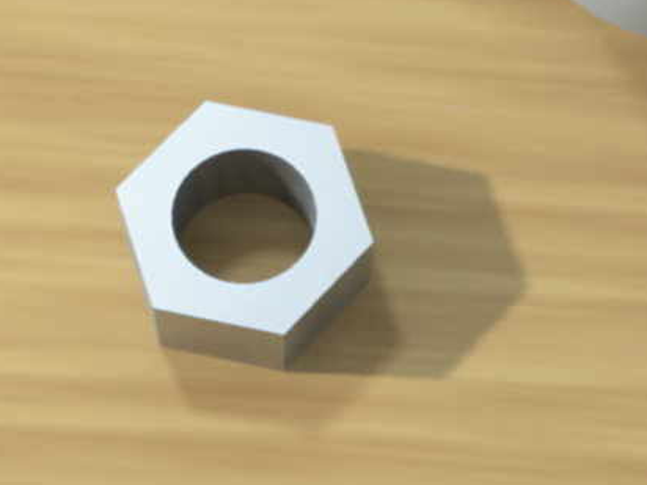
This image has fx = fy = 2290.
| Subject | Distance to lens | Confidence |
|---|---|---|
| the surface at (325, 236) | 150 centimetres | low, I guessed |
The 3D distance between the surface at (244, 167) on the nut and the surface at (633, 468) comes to 8.5 centimetres.
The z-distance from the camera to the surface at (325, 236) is 38.5 centimetres.
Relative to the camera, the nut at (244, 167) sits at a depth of 39.8 centimetres.
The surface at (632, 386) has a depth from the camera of 39.7 centimetres.
